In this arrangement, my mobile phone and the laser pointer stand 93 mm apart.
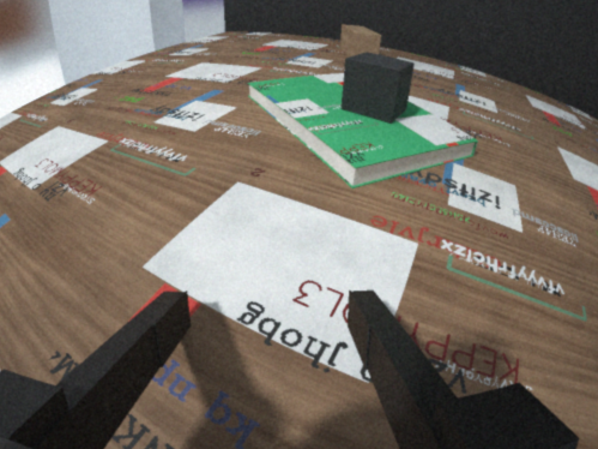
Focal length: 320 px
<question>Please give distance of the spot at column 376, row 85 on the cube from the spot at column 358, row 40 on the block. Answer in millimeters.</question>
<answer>349 mm.</answer>
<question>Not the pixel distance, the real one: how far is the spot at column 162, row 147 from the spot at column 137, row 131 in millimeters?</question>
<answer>57 mm.</answer>
